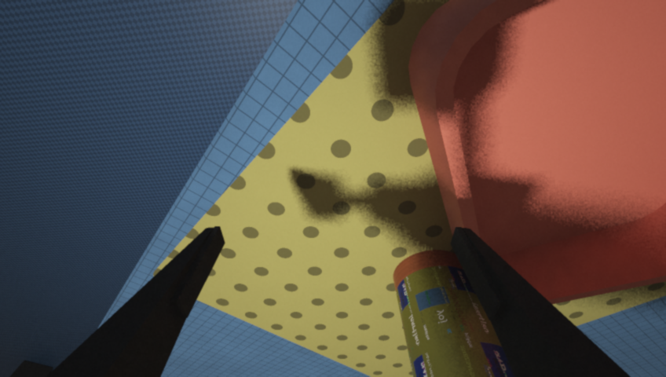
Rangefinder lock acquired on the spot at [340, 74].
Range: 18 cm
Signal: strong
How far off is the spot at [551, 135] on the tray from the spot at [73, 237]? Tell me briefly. 223.1 cm
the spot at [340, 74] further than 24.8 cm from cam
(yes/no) no
